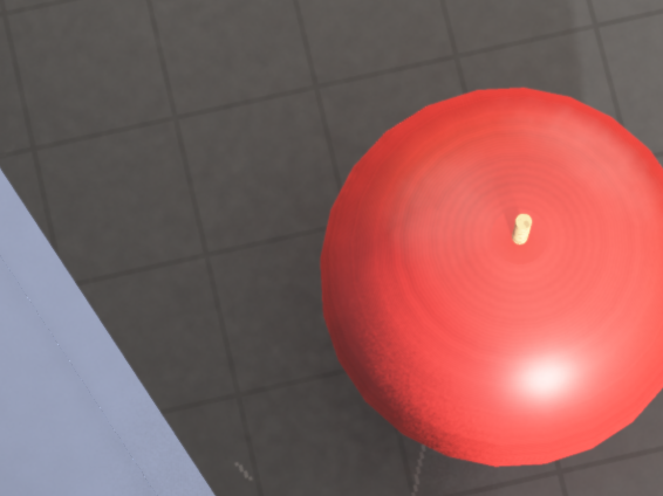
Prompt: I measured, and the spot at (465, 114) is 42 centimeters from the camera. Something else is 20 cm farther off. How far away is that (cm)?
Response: 62 cm

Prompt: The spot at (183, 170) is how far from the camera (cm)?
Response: around 45.8 cm

